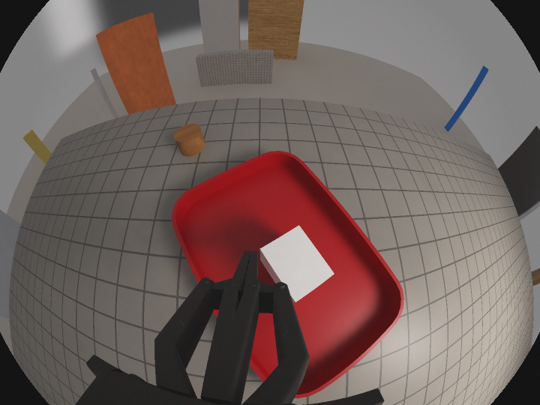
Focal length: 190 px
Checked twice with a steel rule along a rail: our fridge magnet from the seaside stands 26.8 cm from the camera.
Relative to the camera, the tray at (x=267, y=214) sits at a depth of 21.7 cm.
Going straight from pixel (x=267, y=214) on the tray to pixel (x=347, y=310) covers 14.4 cm.
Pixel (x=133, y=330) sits 13.9 cm from the camera.
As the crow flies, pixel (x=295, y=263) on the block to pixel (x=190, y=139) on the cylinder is 21.1 cm.
